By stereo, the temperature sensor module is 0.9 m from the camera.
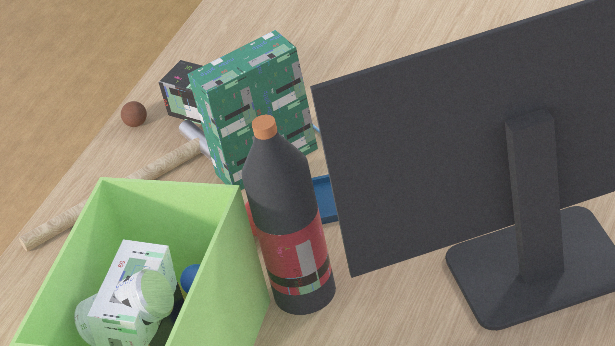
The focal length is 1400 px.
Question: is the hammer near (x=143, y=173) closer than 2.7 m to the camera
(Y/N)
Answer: Y

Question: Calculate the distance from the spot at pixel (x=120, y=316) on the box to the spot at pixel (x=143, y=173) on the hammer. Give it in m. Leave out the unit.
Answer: 0.5

